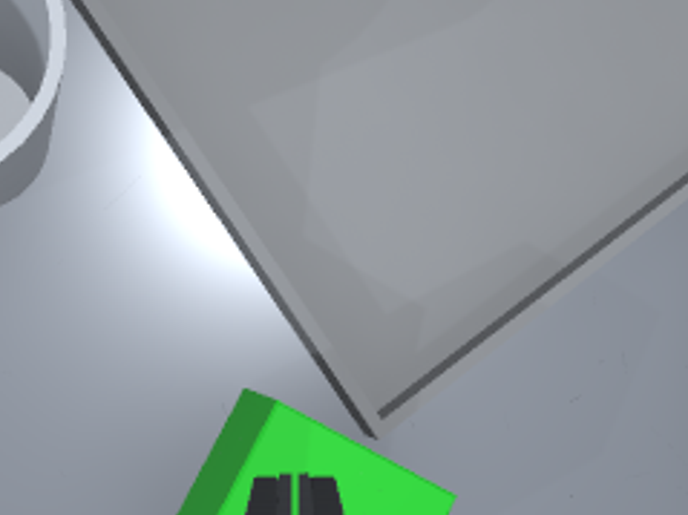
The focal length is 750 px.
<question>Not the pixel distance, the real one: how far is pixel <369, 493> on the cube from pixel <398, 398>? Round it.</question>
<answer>Roughly 6 centimetres.</answer>
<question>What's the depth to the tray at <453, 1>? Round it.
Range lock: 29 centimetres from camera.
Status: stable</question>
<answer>29 centimetres.</answer>
